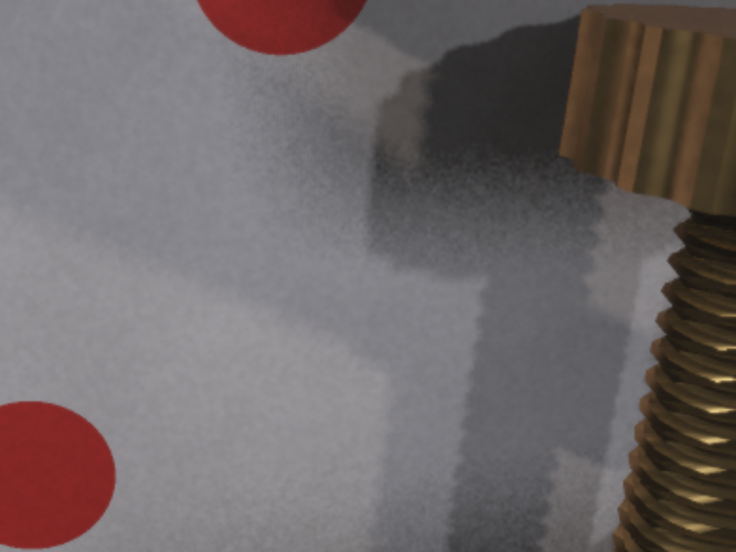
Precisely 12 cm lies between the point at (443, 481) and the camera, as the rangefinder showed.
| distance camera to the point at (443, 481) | 12 cm |
